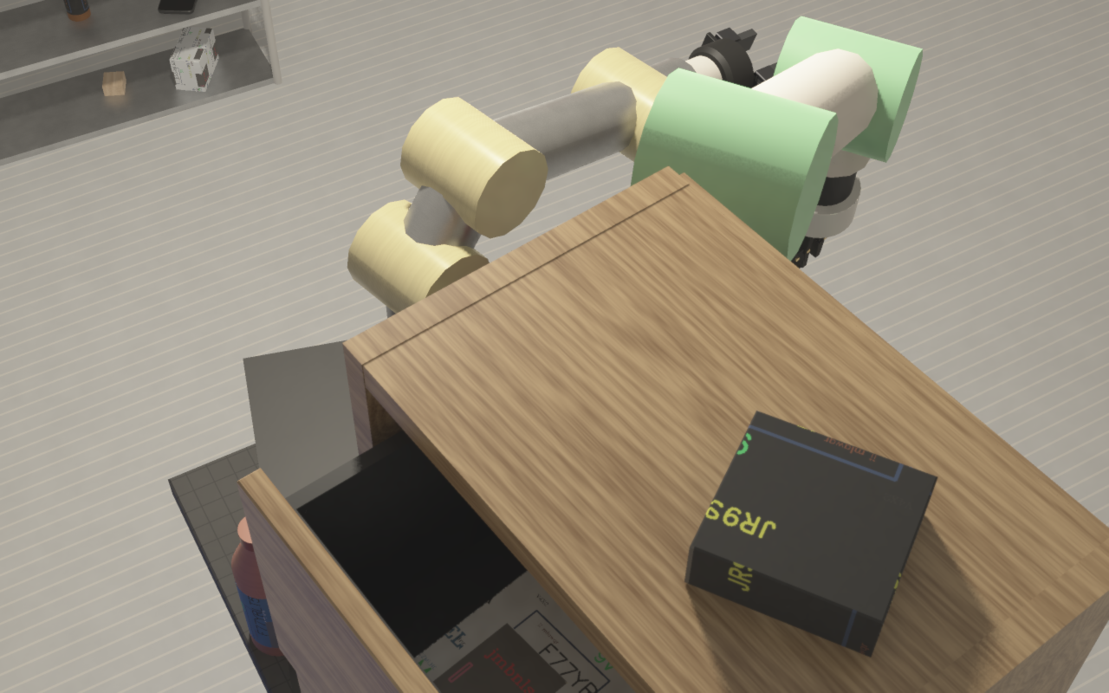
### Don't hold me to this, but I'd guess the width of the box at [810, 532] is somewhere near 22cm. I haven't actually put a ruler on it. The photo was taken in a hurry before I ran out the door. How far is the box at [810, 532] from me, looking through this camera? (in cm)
I'd say 57.9cm.

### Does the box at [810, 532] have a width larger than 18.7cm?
no

